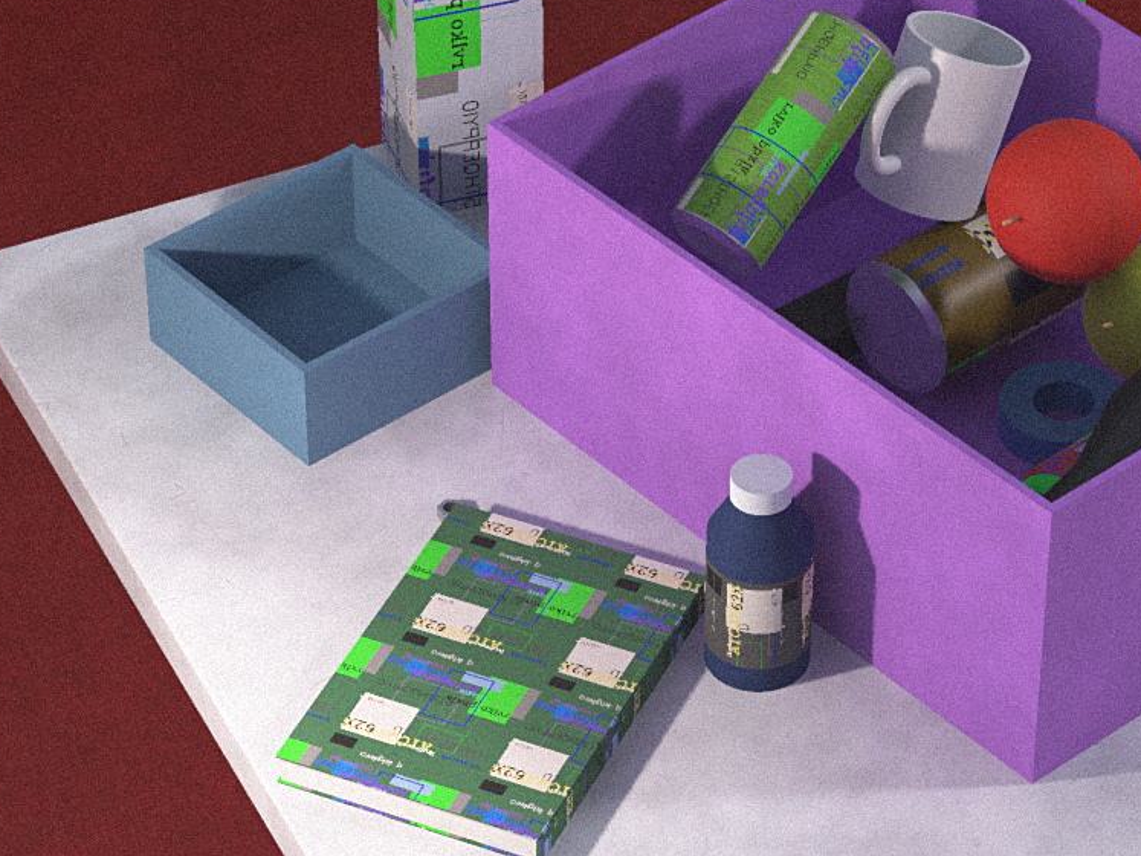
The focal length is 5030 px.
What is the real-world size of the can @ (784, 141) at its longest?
14 cm.
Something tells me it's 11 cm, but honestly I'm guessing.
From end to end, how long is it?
14 cm.
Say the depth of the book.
244 cm.
